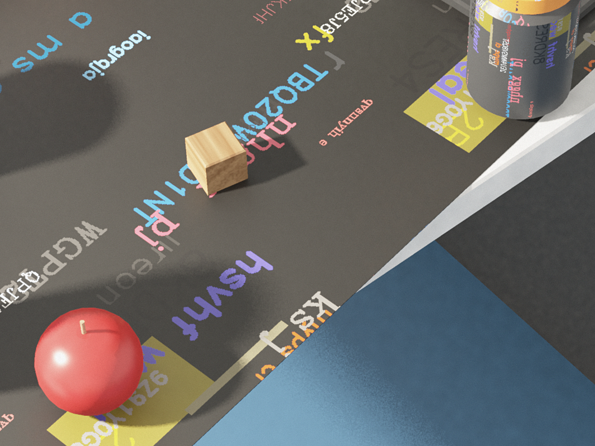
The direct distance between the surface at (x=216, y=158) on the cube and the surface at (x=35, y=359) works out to 7 inches.
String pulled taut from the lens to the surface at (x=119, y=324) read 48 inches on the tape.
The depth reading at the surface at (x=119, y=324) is 48 inches.
